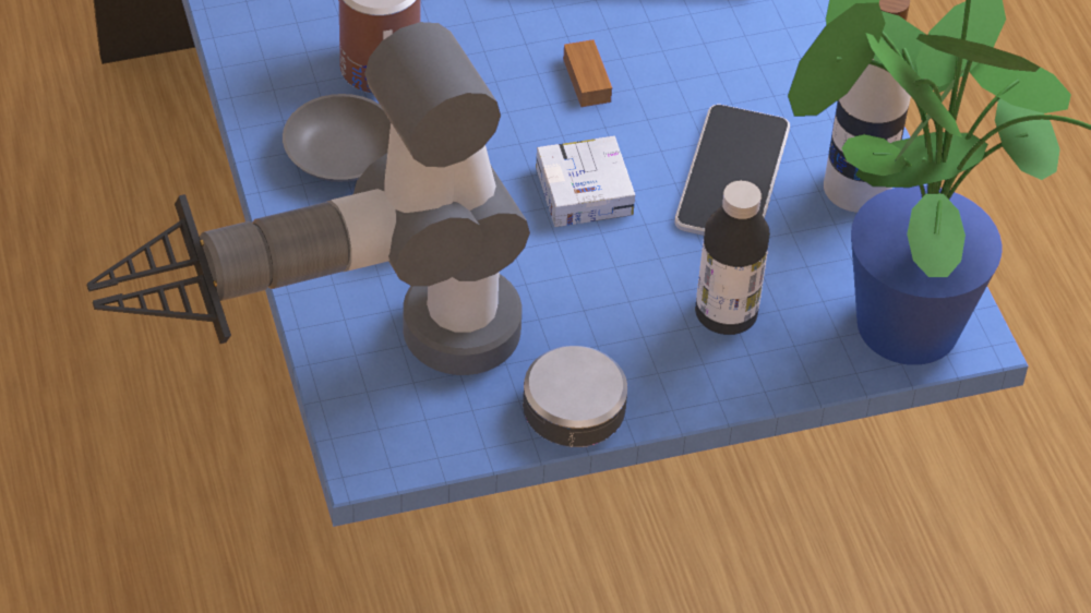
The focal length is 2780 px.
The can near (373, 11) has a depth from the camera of 2.47 meters.
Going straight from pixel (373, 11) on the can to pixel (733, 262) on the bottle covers 0.41 meters.
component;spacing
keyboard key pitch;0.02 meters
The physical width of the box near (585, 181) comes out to 0.08 meters.
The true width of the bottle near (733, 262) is 0.05 meters.
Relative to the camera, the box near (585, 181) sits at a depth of 2.44 meters.
